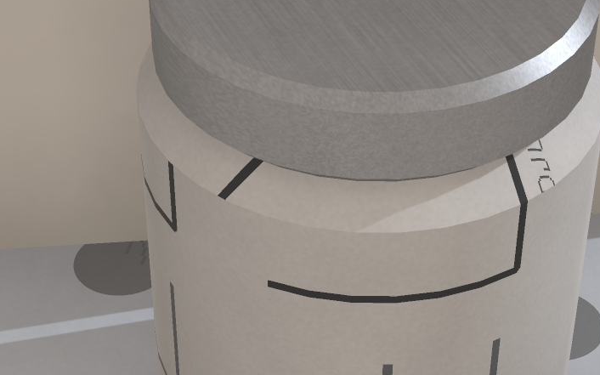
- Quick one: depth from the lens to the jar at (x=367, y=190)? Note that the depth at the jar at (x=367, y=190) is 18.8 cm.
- The stated value is 18.8 cm.
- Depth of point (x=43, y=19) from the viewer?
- That's 25.5 cm.
